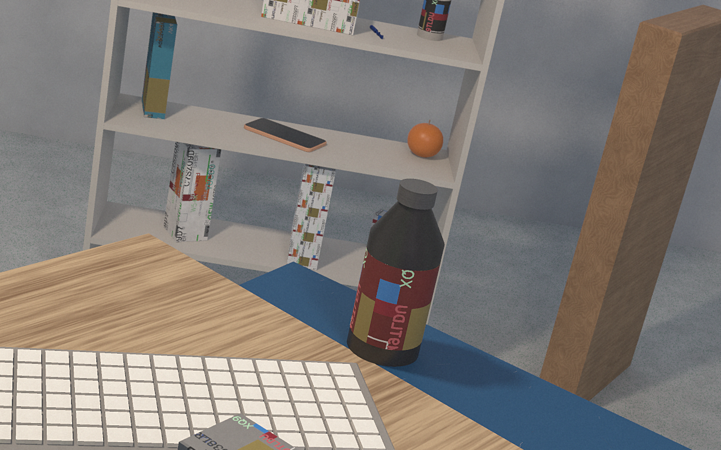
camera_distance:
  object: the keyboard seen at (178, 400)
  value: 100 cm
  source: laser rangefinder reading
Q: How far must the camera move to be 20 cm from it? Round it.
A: 80 cm
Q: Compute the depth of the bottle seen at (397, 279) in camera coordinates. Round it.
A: ~112 cm
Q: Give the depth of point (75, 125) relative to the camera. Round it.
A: ~404 cm
